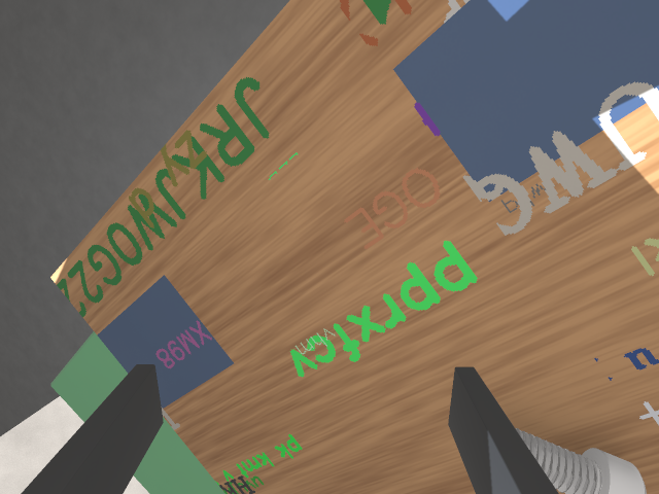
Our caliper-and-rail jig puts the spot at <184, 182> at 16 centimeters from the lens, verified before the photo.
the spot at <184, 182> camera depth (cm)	16
